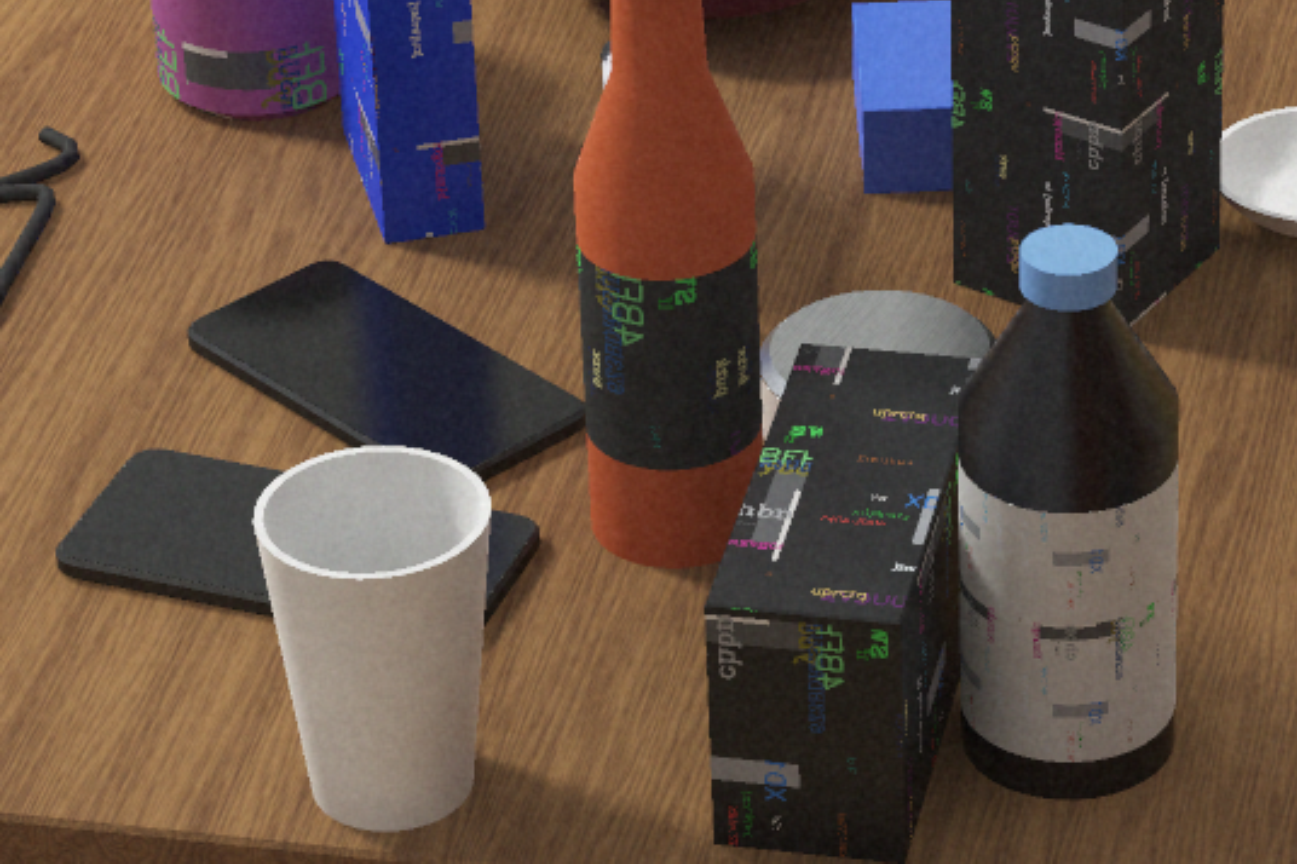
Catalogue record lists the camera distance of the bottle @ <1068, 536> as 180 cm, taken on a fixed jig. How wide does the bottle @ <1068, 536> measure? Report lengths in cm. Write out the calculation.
Distance = 180.0 cm (from the question)
Edge pixels: (959, 513), (1177, 513)
Size in pixels = 1177 - 959 = 218 px
Focal length: about 5670 px
True size = distance * size in pixels / focal length = 180.0 * 218 / 5670 = 6.9 cm
